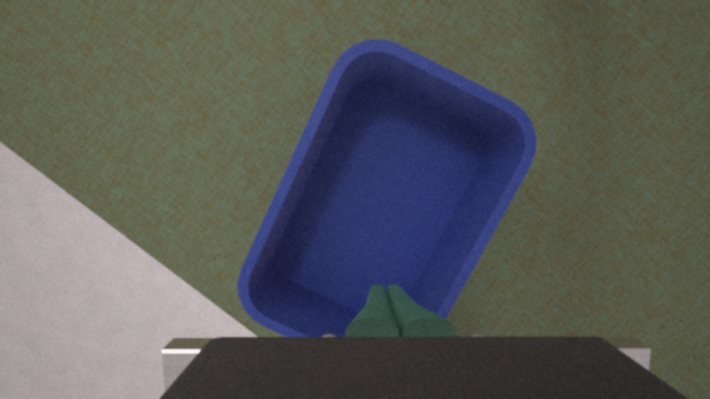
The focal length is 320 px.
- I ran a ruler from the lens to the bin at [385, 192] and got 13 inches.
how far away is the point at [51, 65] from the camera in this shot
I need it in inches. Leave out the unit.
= 12.8
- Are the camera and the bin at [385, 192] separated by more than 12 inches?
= yes
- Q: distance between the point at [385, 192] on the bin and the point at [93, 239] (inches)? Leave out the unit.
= 62.7
